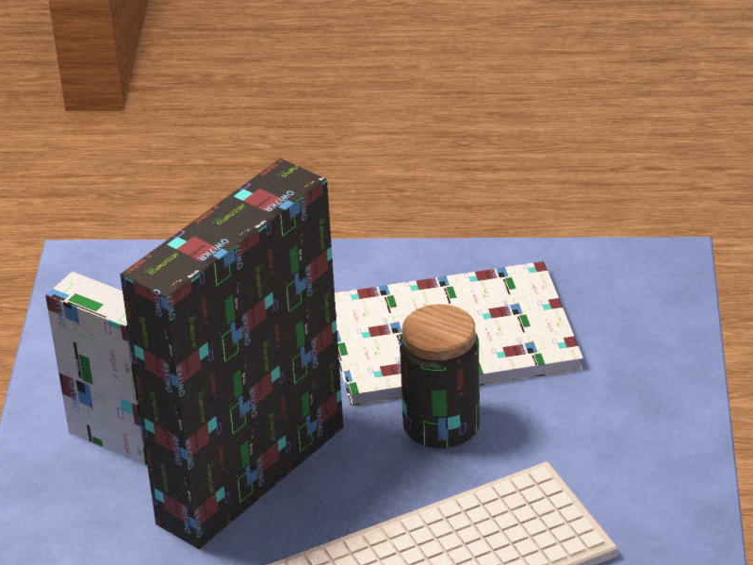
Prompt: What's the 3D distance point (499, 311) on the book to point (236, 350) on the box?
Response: 39 centimetres

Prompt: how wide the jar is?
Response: 7 centimetres

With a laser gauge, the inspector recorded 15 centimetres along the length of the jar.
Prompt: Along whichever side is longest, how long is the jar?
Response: 15 centimetres

